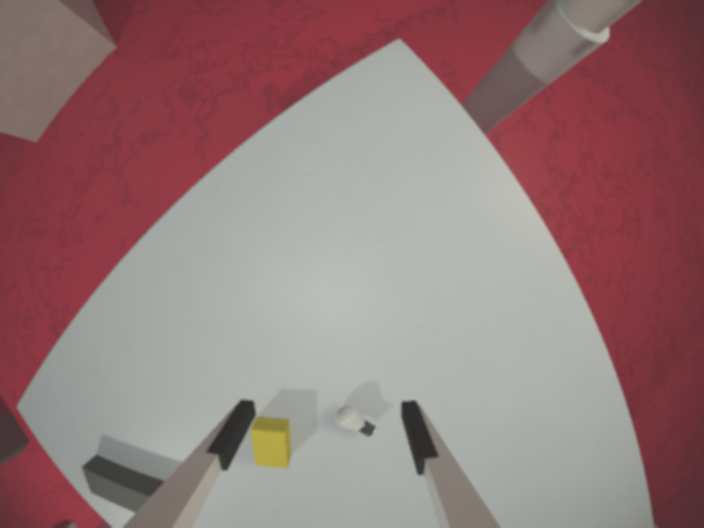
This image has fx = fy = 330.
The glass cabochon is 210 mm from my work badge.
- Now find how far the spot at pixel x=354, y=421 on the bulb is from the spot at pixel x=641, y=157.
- It comes to 1424 mm.
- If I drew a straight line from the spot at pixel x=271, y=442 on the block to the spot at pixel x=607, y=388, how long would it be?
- Estimated: 395 mm.
